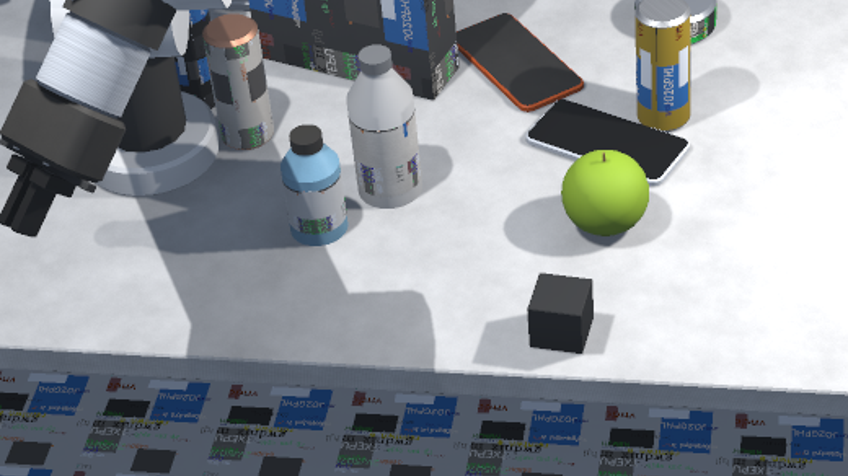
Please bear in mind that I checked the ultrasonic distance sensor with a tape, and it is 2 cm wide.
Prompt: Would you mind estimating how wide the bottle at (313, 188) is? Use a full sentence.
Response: In reality, the bottle at (313, 188) is 5 cm wide.

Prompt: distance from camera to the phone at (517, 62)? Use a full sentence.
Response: The camera sees the phone at (517, 62) at a depth of 216 cm.

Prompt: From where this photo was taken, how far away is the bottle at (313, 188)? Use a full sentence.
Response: The depth of the bottle at (313, 188) is 192 cm.

